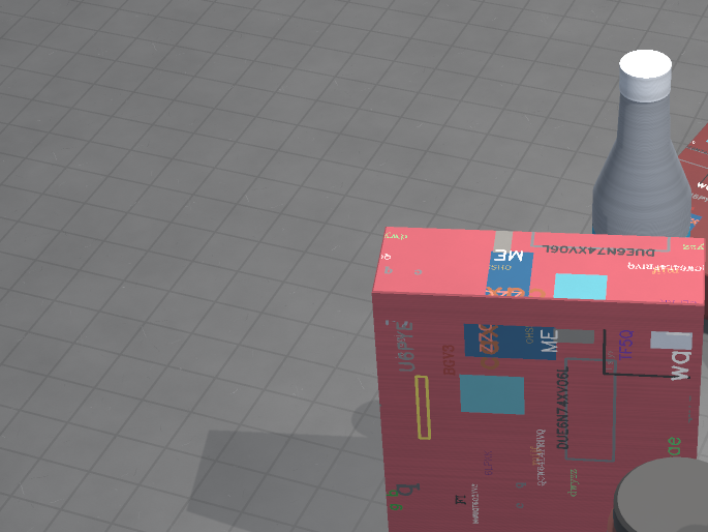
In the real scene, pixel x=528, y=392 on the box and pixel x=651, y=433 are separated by 0.071 m, point to point.
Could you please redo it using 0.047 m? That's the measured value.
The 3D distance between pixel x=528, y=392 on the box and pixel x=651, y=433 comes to 0.047 m.
